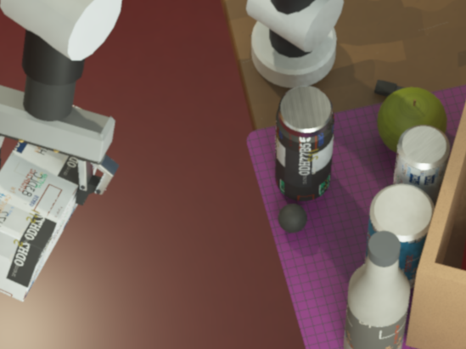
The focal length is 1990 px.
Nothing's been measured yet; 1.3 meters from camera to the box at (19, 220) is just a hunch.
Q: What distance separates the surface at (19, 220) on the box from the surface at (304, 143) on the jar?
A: Around 0.37 meters.
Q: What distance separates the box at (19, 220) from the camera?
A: Looks like 1.78 meters.
